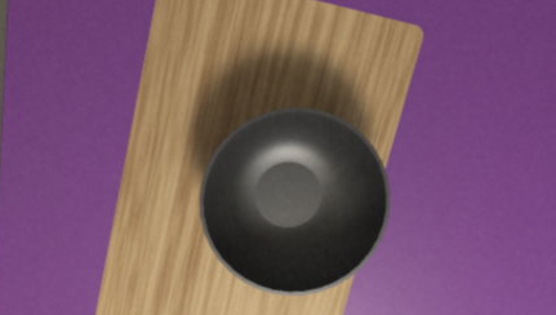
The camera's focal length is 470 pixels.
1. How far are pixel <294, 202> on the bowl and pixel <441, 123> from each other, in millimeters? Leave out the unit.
141
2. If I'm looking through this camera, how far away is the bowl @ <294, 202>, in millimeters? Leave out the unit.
407
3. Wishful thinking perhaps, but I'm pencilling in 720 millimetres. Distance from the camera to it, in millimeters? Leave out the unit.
407
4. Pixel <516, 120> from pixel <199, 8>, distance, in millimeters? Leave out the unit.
283
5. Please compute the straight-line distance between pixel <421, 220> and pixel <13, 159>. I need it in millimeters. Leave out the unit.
359
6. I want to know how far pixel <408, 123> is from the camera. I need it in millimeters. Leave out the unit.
415
